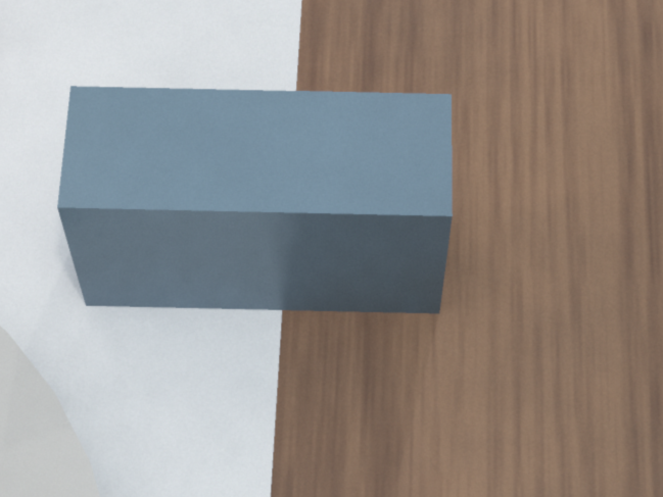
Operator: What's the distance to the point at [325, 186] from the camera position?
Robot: ~38.5 centimetres
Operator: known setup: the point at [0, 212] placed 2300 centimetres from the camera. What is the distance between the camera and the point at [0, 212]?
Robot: 2300 centimetres can't be right. It looks like about 43.9 centimetres.
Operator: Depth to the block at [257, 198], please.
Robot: ~38.4 centimetres
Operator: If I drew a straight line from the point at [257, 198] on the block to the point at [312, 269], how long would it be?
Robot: ~3 centimetres
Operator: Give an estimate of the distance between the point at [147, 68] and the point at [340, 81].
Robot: ~5.1 centimetres
